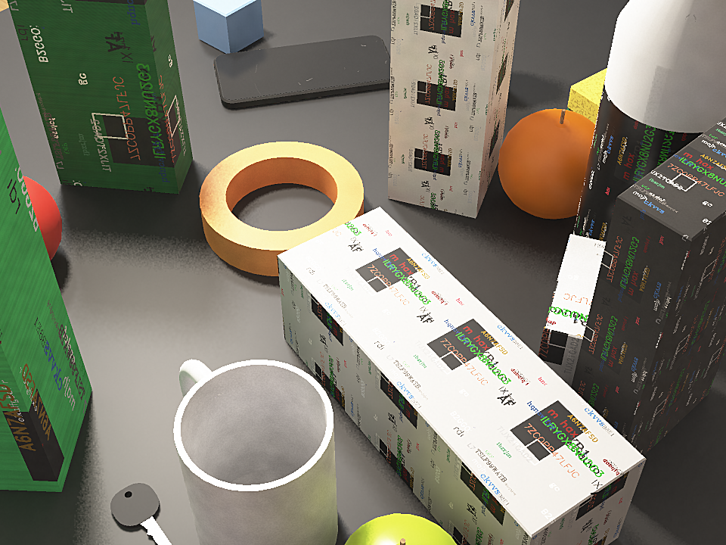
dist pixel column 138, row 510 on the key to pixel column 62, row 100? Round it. That's roughly 29 centimetres.
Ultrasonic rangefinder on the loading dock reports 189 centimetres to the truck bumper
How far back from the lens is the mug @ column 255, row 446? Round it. The mug @ column 255, row 446 sits about 52 centimetres away.
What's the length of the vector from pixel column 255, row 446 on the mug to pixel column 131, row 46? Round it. Around 27 centimetres, point to point.
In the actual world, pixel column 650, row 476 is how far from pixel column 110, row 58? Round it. Looks like 41 centimetres.
